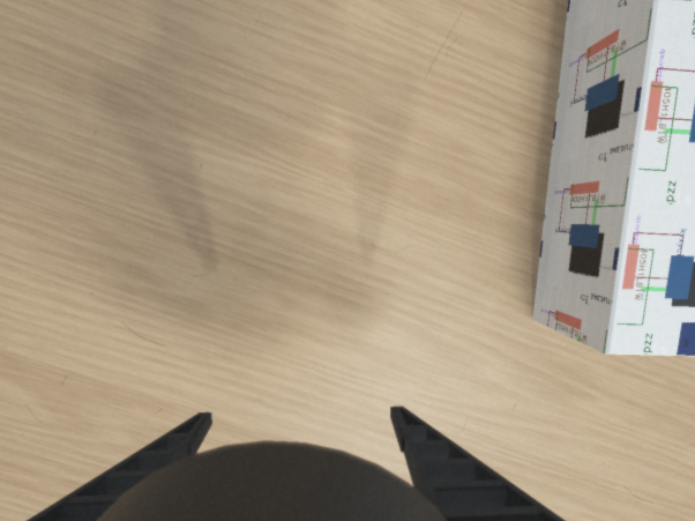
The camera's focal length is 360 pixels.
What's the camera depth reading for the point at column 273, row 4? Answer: 5.6 inches
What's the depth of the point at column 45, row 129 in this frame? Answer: 5.5 inches
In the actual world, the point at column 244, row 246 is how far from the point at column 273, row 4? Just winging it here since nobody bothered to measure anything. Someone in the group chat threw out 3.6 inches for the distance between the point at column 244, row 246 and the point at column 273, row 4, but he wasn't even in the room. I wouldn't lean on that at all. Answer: 3.8 inches
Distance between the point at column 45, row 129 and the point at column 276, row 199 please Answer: 3.7 inches
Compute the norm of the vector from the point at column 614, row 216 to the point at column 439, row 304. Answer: 2.8 inches
